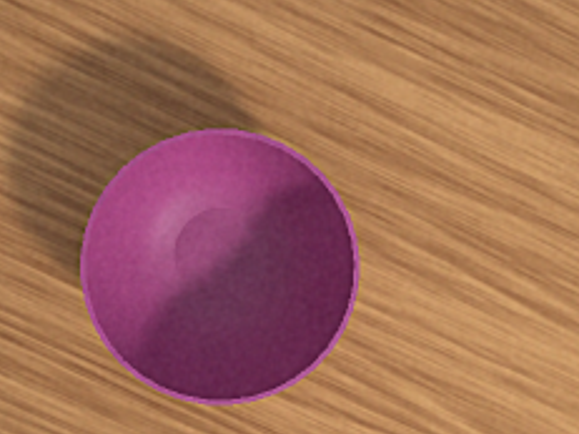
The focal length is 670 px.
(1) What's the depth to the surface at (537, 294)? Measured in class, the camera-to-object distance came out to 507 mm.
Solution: 507 mm
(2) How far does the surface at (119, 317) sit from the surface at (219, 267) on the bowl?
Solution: 83 mm
